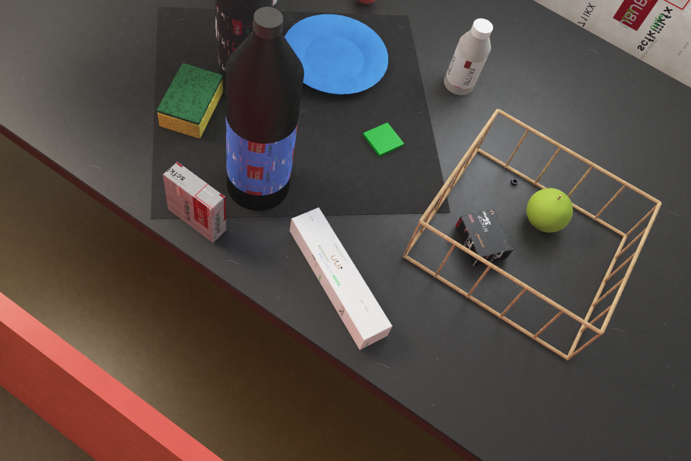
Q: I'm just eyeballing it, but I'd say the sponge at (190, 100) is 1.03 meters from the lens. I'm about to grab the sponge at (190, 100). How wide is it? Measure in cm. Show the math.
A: Distance from the camera: about 97.4 cm
Endpoints: (167, 89), (213, 111)
Size in the image = sqrt((213 - 167)^2 + (111 - 89)^2) = 51 px
Focal length: about 670 px
True size = distance from the camera * size in the image / focal length = 97.4 * 51 / 670 = 7.4 cm
